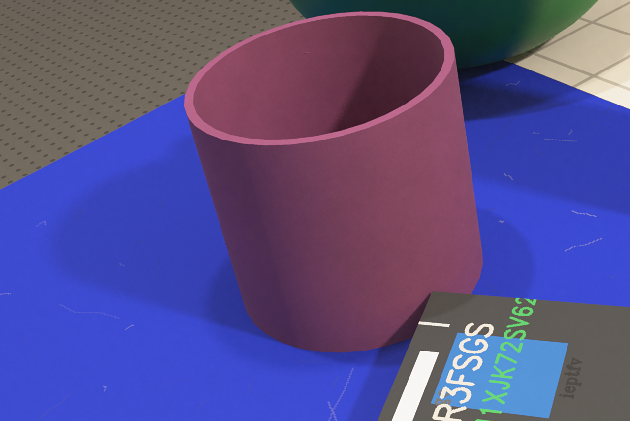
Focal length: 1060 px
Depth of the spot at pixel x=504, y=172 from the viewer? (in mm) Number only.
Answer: 409
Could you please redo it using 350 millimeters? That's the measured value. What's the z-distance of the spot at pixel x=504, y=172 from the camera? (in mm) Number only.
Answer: 350
